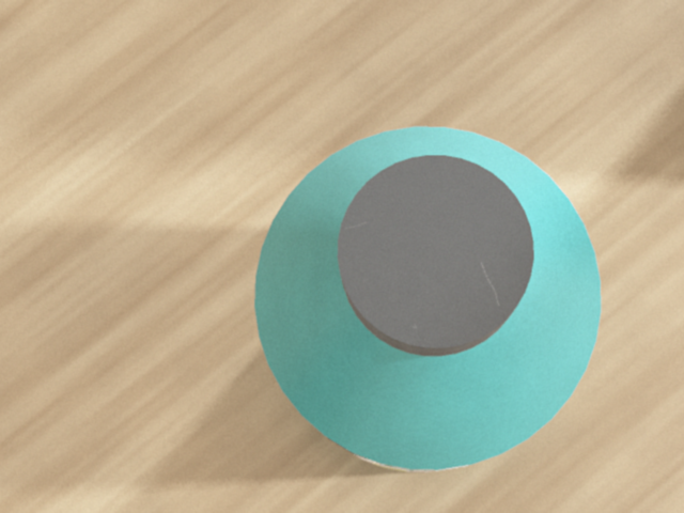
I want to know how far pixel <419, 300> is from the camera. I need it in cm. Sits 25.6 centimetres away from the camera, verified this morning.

25.6 centimetres

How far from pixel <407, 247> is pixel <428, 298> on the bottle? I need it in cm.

1.2 centimetres

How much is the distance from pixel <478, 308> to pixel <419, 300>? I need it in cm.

1.2 centimetres

